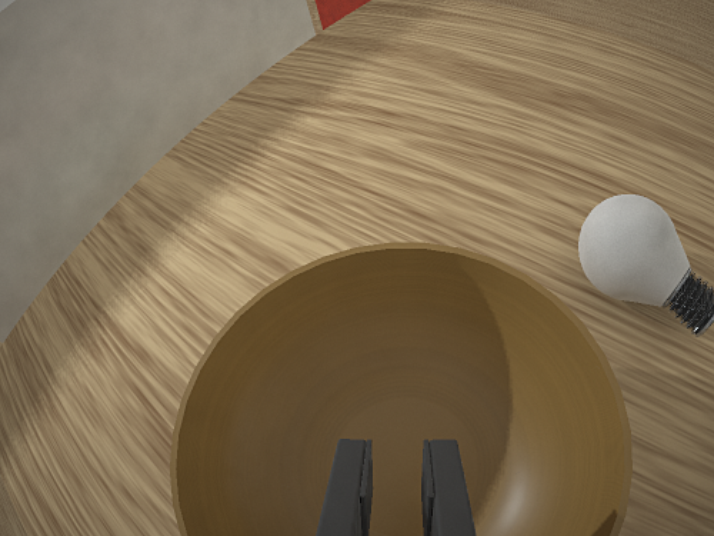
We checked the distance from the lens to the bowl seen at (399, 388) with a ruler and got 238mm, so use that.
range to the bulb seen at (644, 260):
192mm
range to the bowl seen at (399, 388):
238mm
